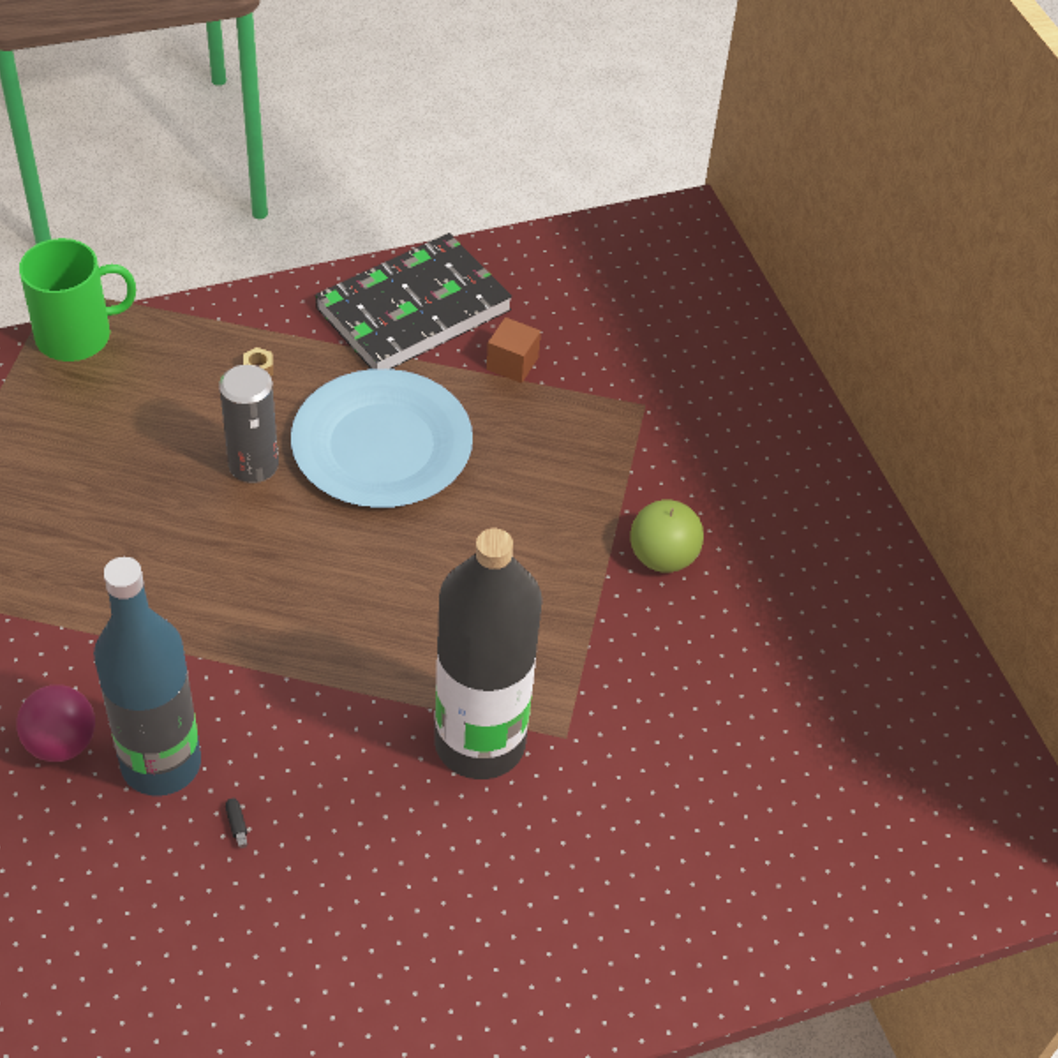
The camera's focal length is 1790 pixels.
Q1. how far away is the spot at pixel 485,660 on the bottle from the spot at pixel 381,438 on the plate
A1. Roughly 1.5 feet.

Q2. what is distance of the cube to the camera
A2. Roughly 6.5 feet.

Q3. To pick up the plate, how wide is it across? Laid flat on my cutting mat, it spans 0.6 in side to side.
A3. It looks closer to 0.6 feet, so I'd double-check that 0.6 in.

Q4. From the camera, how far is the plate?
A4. Roughly 6.3 feet.

